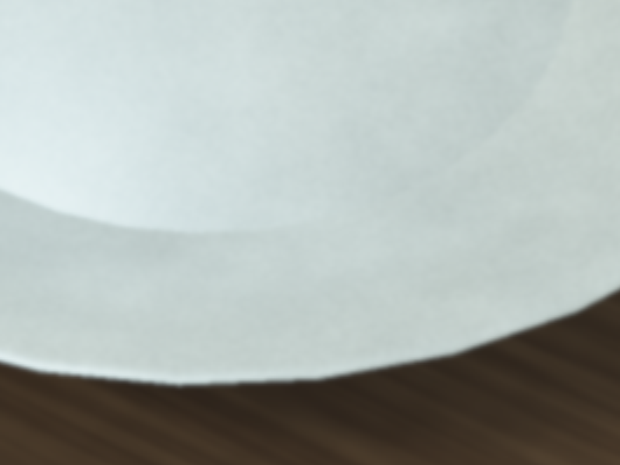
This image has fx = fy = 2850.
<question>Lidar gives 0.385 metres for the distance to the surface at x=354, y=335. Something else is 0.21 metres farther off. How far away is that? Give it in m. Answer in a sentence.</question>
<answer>That comes to 0.595 metres.</answer>
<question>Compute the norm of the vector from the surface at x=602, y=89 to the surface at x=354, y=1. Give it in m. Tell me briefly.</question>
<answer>Straight line: 0.044 metres.</answer>
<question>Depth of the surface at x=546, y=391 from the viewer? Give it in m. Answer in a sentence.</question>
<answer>The camera is 0.413 metres from the surface at x=546, y=391.</answer>
